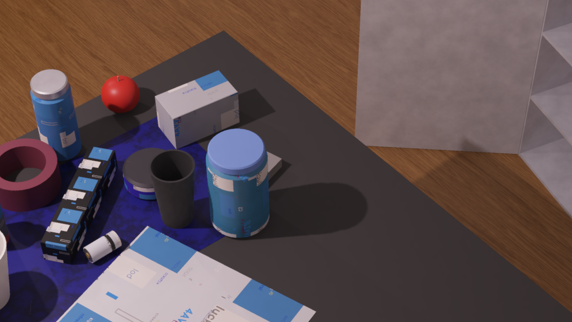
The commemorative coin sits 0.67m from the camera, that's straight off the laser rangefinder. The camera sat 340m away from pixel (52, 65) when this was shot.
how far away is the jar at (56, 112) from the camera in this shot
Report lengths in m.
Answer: 1.81m
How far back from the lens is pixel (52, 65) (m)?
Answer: 340m can't be right. It looks like about 3.19m.
